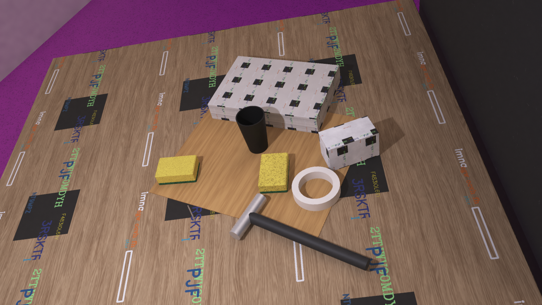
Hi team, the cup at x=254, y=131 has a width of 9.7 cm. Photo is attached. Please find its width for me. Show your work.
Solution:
Real size = 9.7 cm (your figure)
So the width is 9.7 cm.
